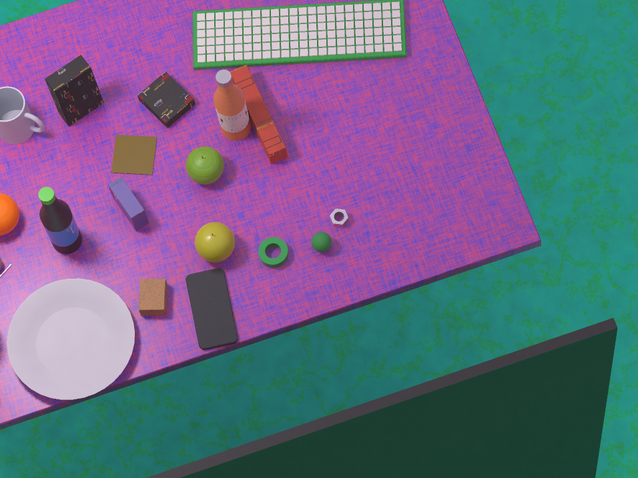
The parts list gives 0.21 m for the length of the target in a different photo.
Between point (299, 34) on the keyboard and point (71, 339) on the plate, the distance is 0.78 m.
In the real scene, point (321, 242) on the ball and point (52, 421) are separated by 1.21 m, point to point.
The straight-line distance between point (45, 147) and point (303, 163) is 0.53 m.
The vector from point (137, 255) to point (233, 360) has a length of 0.96 m.
